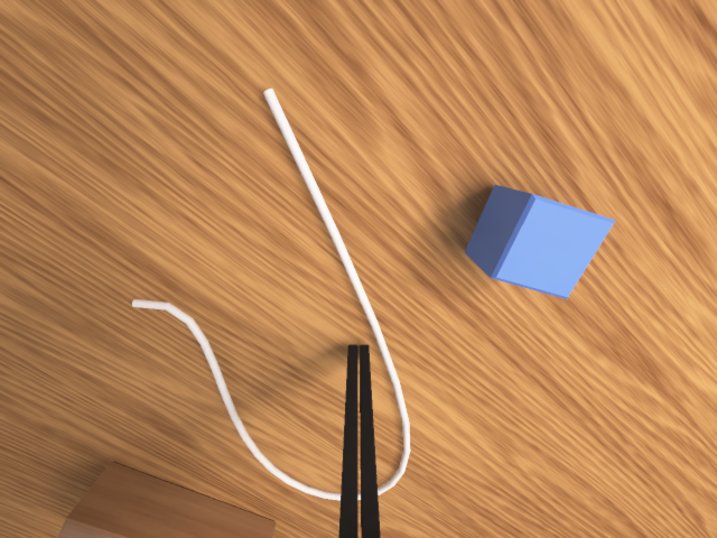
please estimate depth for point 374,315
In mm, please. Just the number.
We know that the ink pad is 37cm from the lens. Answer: 146
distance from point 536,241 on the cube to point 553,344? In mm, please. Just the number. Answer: 84
